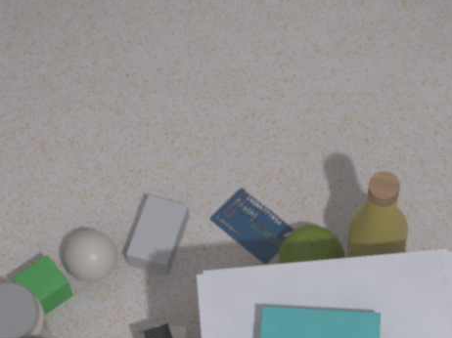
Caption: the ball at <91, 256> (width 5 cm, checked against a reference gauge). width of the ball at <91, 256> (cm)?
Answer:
5 cm
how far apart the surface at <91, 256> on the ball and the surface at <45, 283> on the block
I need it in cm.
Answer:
approx. 5 cm
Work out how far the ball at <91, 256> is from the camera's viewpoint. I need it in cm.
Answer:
approx. 143 cm
